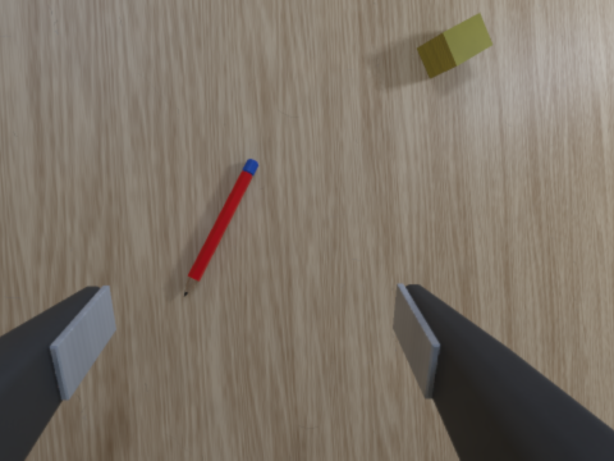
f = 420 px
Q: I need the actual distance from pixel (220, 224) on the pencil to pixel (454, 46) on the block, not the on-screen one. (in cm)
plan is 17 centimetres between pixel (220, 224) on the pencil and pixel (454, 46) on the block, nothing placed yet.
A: 22 centimetres
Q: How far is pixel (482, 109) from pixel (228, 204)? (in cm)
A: 25 centimetres
